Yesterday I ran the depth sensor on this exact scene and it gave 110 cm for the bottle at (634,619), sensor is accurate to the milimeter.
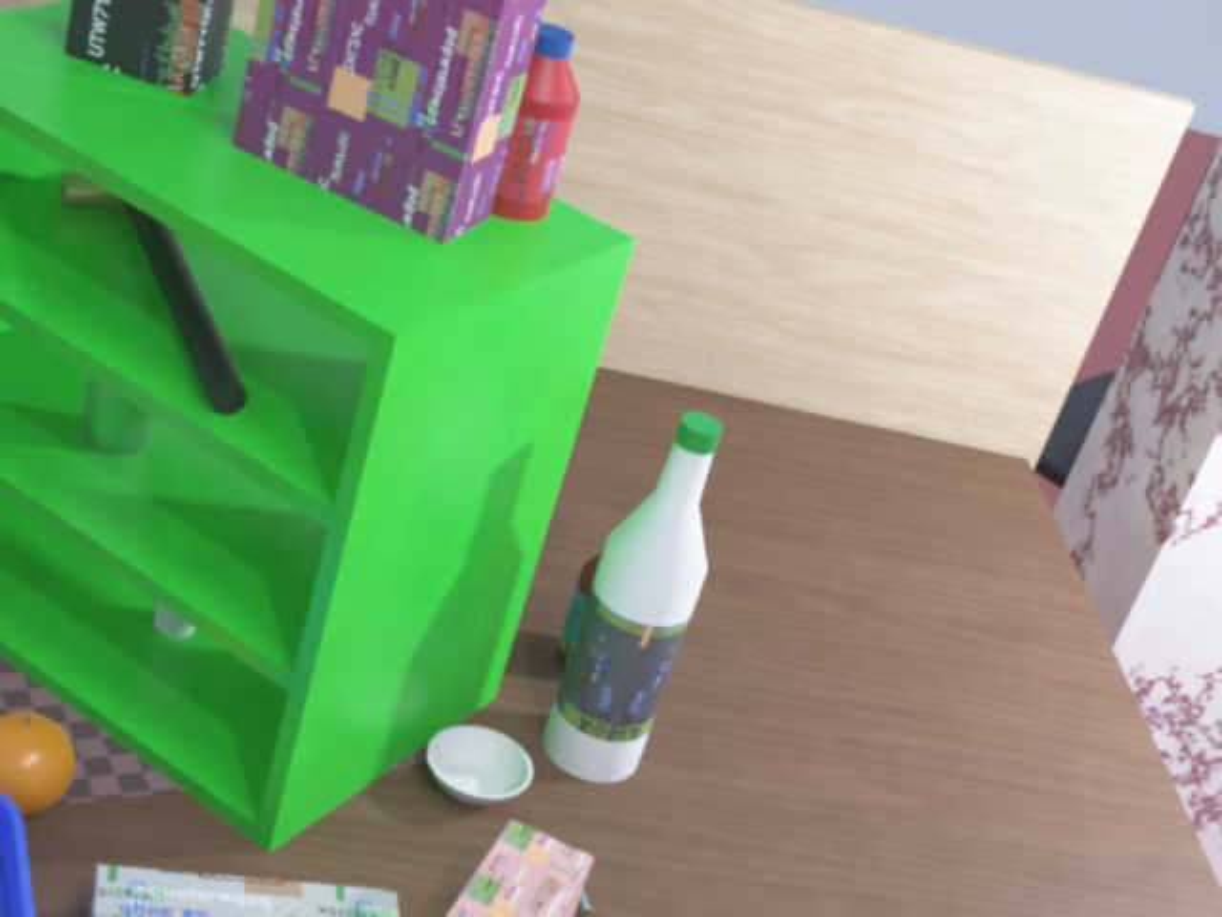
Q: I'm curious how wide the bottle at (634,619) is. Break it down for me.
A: Depth ≈ 110.0 cm (given)
Edge pixels: (594, 580), (690, 612)
Apparent size = √((690 - 594)² + (612 - 580)²) = 101 px
Focal length ≈ 2000 px
Physical size = depth · apparent size / focal length = 110.0 · 101 / 2000 = 5.6 cm
